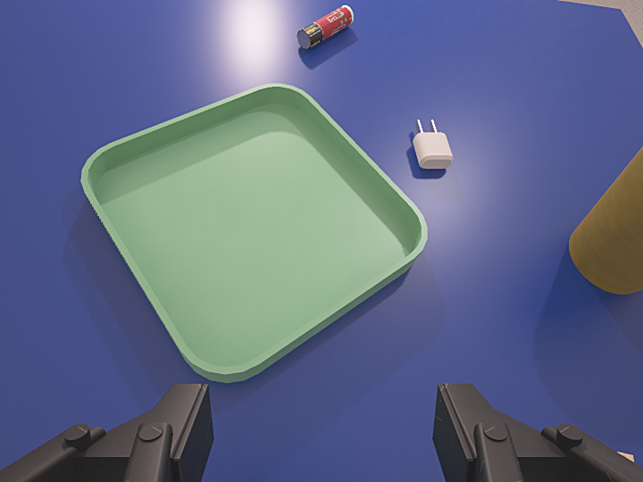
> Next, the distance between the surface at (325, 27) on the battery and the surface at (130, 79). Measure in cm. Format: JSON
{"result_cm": 18.5}
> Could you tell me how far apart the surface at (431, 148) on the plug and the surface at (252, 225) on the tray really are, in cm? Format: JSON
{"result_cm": 15.9}
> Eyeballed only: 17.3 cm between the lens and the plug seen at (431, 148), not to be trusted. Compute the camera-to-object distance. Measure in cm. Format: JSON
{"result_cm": 35.8}
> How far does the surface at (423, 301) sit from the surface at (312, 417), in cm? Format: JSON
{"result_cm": 10.9}
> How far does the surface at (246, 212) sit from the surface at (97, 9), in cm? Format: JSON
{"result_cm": 27.2}
